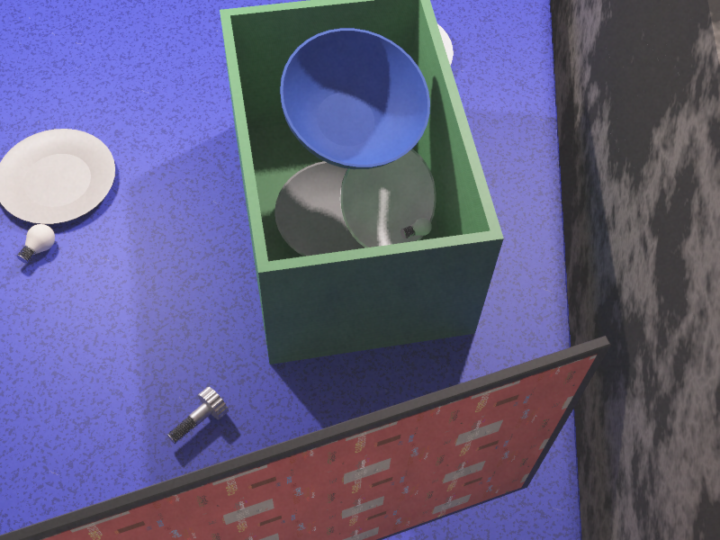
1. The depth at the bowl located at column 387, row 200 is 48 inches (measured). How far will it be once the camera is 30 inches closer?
That comes to 18 inches.
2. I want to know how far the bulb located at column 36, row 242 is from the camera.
The depth is 47.5 inches.
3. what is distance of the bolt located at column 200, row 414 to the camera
That's 43.1 inches.
